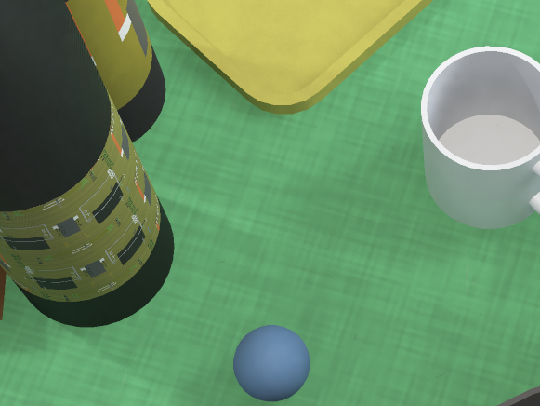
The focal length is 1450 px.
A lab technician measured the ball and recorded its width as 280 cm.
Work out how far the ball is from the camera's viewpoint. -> 73.9 cm
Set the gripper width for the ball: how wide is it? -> It looks closer to 3.9 cm, so I'd double-check that 280 cm.
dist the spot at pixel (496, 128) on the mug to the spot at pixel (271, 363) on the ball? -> 19.3 cm
